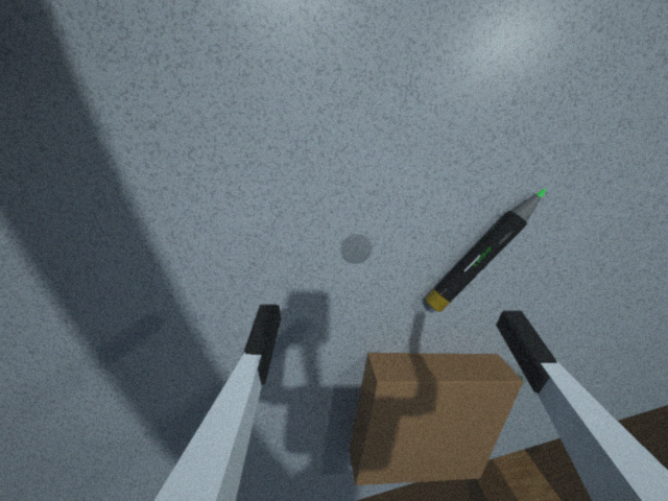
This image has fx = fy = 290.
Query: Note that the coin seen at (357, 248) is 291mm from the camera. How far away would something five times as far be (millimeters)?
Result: 1455
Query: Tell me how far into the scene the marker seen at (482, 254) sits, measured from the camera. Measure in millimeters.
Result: 290
